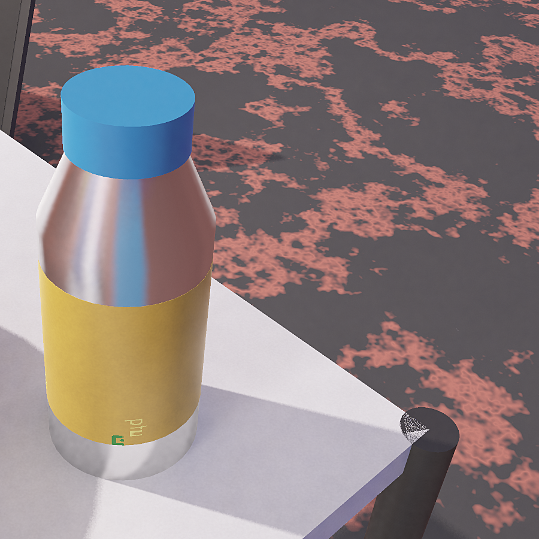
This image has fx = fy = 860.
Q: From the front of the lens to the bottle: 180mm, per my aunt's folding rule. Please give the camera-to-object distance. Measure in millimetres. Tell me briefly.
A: 180mm from the camera.
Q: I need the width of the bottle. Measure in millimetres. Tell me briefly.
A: 39mm
